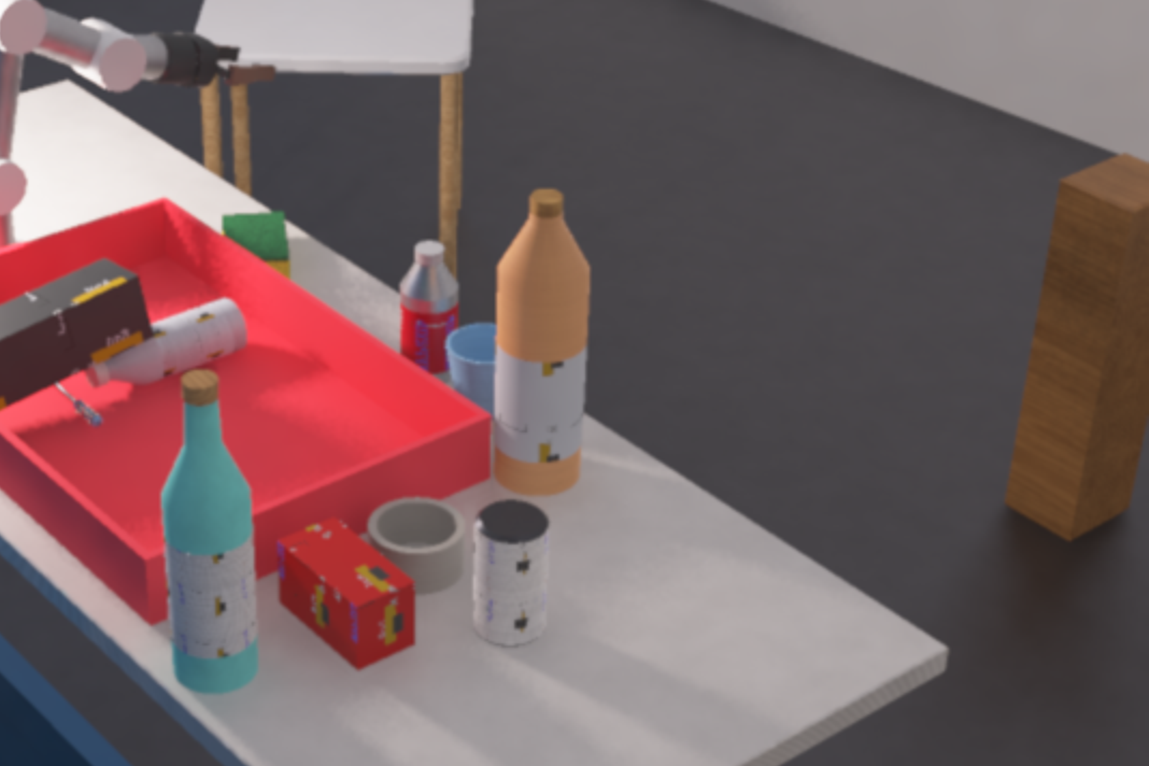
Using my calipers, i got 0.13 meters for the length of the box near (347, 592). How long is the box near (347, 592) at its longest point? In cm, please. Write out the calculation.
Real size ≈ 13.0 cm (your figure)
Answer: 13.0 cm
